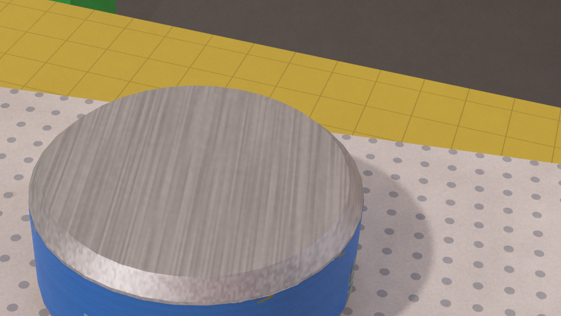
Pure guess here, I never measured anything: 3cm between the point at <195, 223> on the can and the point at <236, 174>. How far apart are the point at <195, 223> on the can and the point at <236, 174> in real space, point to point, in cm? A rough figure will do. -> 2cm
